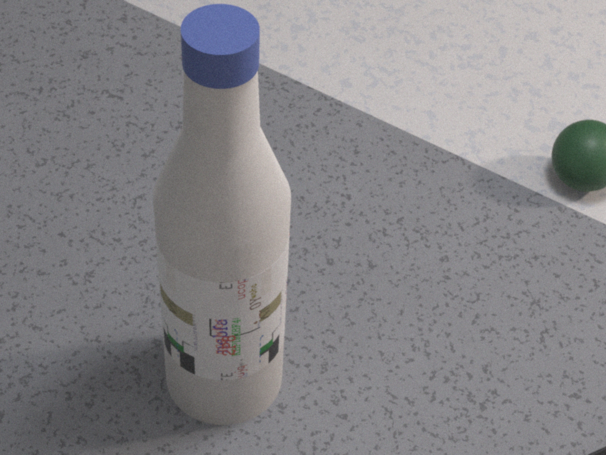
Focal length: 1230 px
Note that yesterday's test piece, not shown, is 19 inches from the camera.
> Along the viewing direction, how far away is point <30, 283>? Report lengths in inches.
26.6 inches
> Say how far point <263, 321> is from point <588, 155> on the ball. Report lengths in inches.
9.7 inches
